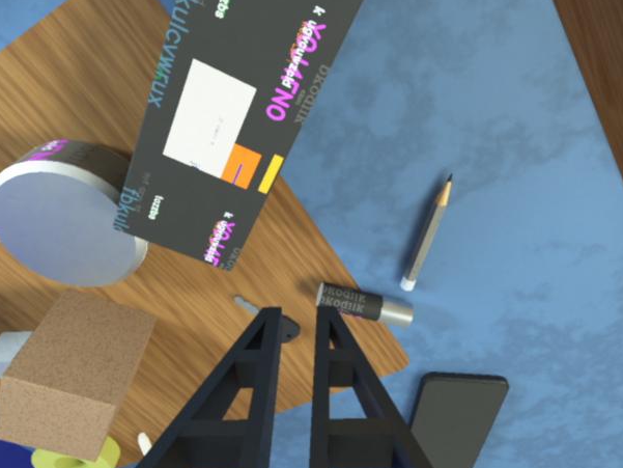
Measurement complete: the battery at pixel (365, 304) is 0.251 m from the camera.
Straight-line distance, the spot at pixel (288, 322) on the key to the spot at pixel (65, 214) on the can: 0.132 m.
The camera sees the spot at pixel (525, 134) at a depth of 0.204 m.
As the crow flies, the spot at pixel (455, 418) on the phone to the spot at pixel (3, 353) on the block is 0.292 m.
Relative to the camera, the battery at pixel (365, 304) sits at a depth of 0.251 m.
